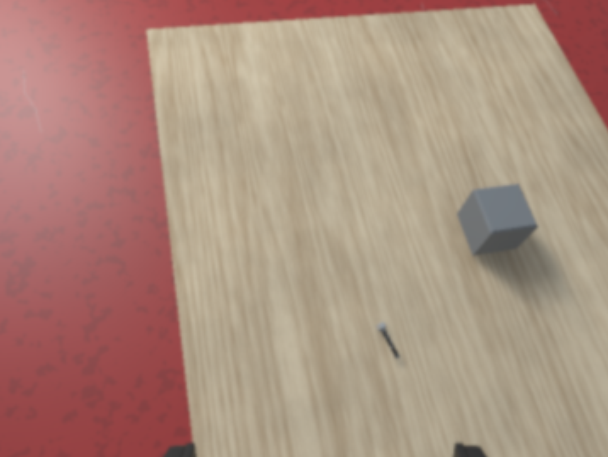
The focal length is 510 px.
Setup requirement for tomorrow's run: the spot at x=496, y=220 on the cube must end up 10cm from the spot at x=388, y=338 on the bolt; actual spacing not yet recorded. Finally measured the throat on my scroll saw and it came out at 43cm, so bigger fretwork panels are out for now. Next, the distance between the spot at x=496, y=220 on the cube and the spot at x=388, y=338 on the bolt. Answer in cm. A straight line from the spot at x=496, y=220 on the cube to the spot at x=388, y=338 on the bolt would be 8cm long.
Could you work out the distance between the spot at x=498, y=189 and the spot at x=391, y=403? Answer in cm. Going straight from the spot at x=498, y=189 to the spot at x=391, y=403 covers 13cm.
